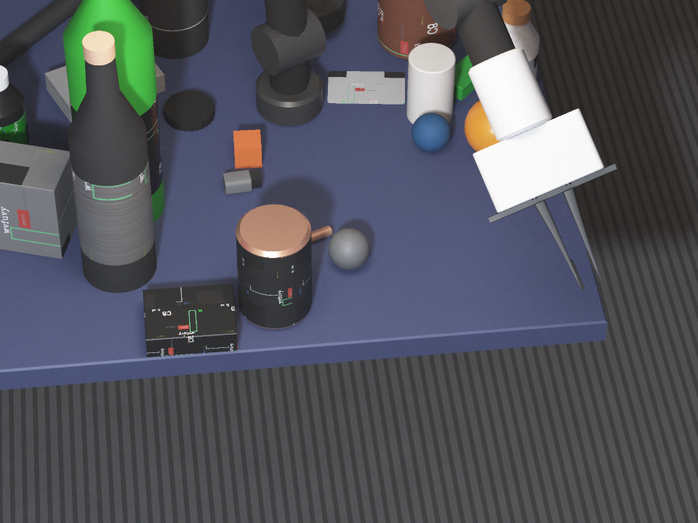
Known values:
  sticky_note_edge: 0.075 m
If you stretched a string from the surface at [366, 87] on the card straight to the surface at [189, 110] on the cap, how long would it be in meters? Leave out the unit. 0.2
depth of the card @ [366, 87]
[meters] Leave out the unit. 2.5
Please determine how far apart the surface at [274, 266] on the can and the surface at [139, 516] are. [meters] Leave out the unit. 0.81
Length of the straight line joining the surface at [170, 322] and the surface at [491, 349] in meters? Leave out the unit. 0.33
